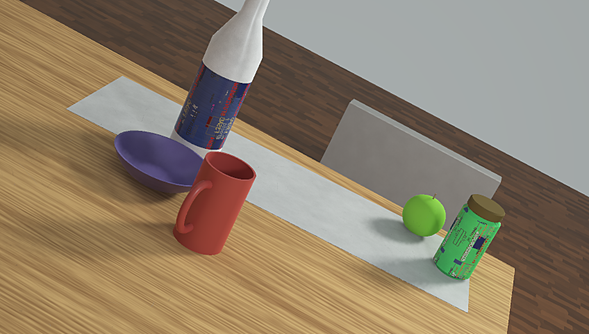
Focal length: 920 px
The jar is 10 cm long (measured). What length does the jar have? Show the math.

True span ≈ 10.0 cm (from the question)
There's nothing to calculate: the length is 10.0 cm.
